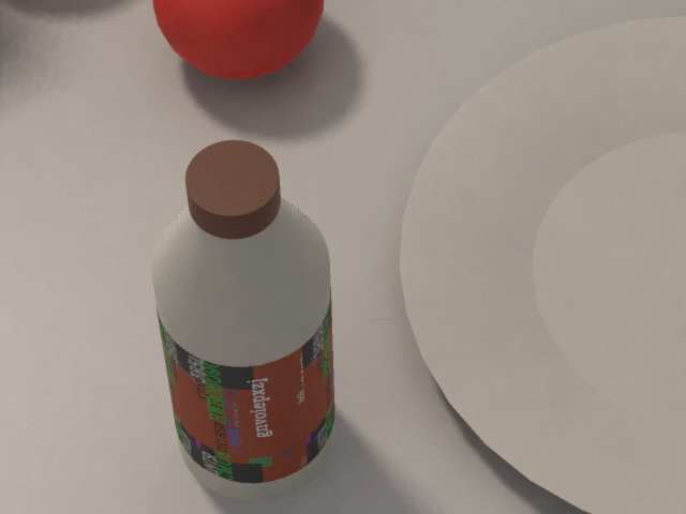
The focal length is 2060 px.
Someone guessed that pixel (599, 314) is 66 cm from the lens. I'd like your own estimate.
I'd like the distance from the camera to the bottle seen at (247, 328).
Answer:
Depth: 67.9 cm.
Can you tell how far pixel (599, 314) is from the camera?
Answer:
It's roughly 81.7 cm from the lens.
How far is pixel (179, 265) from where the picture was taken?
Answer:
The camera is 67.9 cm from pixel (179, 265).
